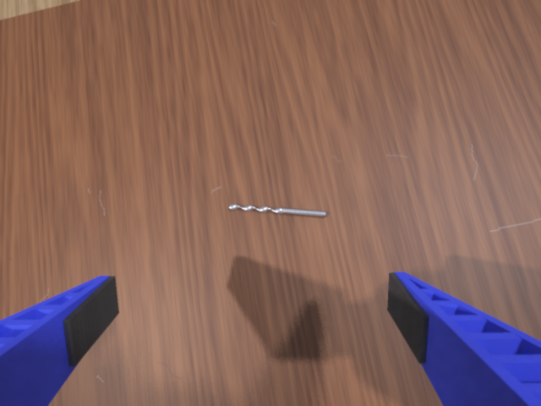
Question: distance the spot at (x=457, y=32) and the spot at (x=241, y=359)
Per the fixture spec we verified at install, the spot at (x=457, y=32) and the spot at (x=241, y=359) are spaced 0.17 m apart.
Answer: That's given as 0.17 m.

